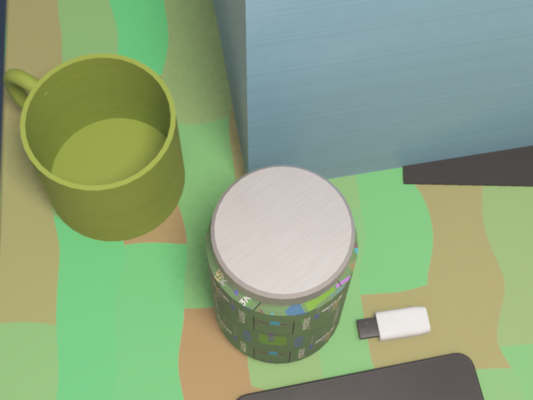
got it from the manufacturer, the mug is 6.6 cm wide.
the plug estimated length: 3.3 cm
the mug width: 6.6 cm
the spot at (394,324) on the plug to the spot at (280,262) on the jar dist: 10.3 cm
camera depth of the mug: 48.7 cm
